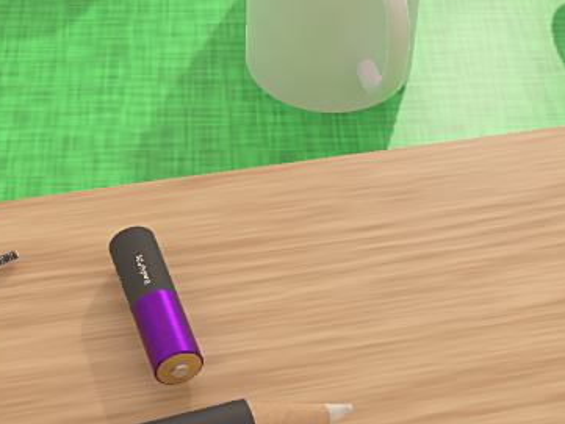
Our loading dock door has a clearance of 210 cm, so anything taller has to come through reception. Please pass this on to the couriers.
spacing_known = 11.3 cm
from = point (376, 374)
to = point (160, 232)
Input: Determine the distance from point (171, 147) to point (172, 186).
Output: 34.1 cm.
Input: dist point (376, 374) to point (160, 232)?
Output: 11.3 cm.
